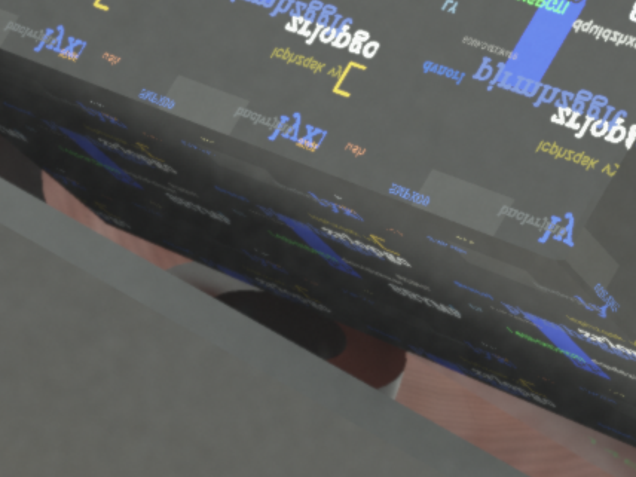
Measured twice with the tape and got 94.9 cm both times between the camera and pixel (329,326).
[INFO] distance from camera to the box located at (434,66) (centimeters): 63.8
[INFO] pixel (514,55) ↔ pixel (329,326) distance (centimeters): 32.9
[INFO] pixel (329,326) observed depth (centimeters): 94.9
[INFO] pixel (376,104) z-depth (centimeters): 64.1
